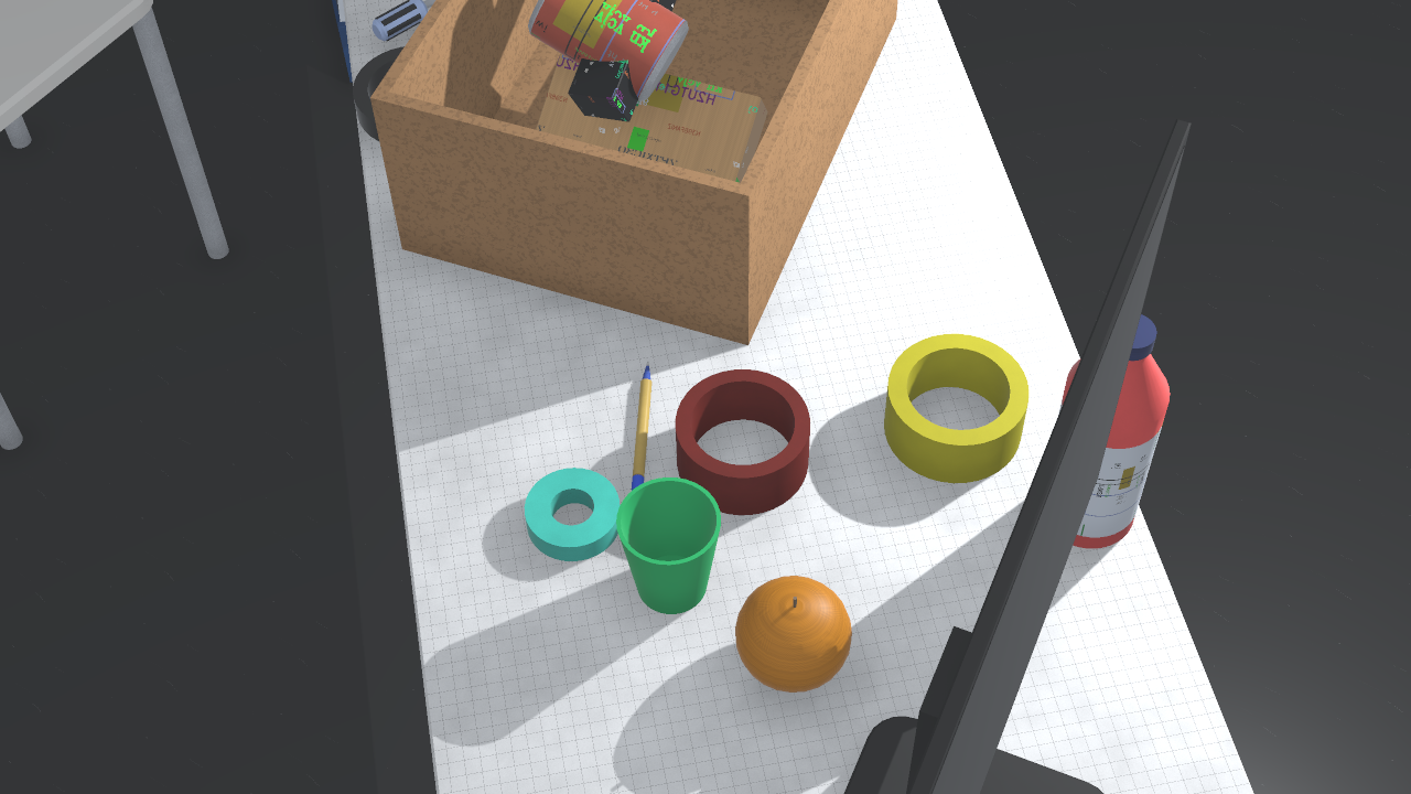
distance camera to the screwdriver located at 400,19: 1.7m
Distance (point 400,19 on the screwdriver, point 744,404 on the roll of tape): 0.5m
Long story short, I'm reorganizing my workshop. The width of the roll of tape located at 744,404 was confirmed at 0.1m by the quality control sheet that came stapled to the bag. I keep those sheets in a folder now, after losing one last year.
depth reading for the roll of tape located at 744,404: 1.5m
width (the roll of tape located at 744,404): 0.1m
